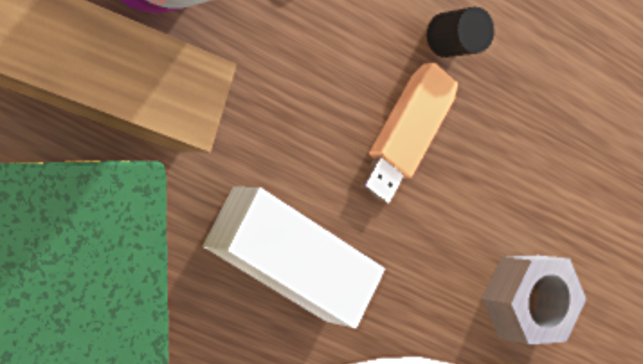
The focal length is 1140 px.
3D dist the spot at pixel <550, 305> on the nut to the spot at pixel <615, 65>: 10cm
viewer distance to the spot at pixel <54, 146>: 36cm
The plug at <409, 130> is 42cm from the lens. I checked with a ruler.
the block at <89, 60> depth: 34cm
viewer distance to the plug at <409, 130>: 42cm
